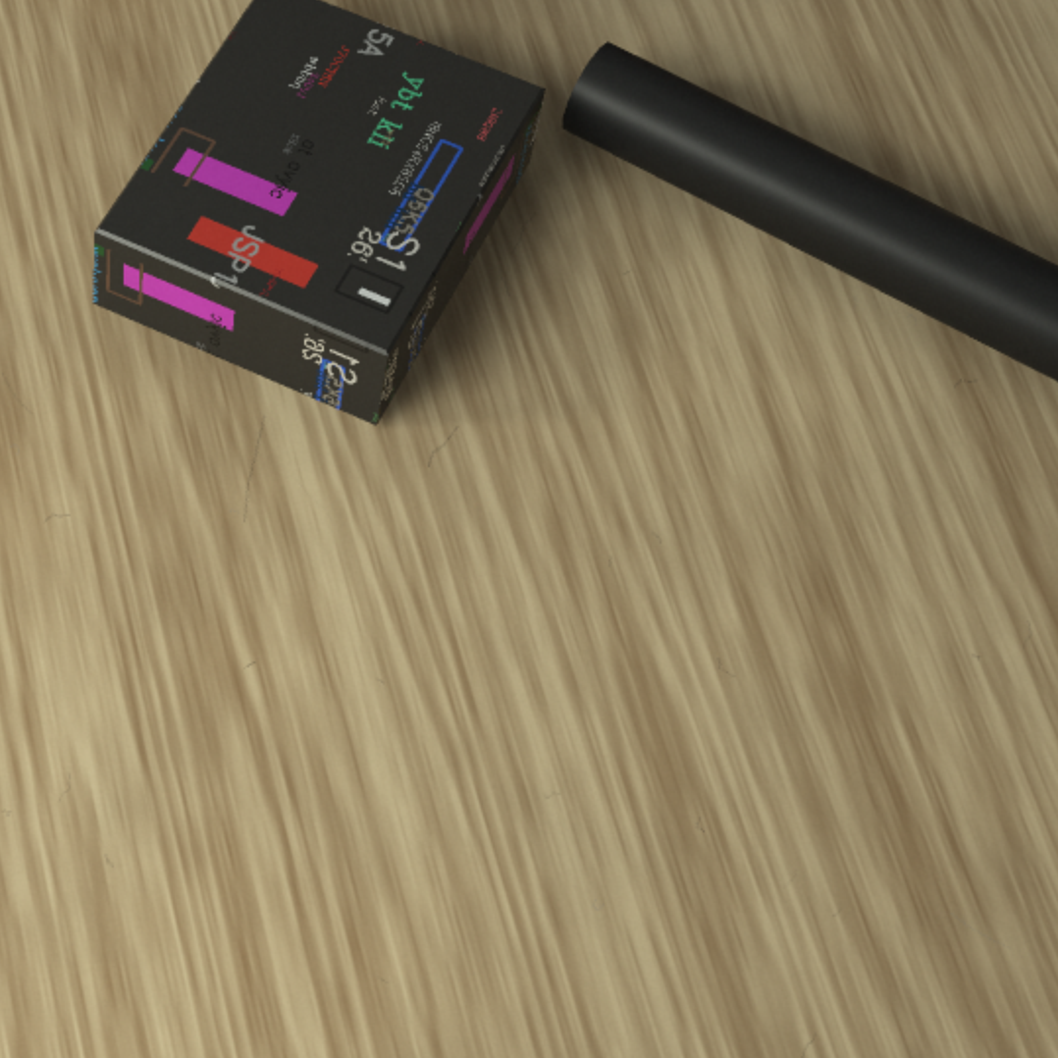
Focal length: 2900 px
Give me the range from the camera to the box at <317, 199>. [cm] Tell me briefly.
The camera sees the box at <317, 199> at a depth of 69.1 centimetres.
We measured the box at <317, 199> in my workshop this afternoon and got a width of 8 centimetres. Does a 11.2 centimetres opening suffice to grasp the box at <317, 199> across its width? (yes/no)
Yes.
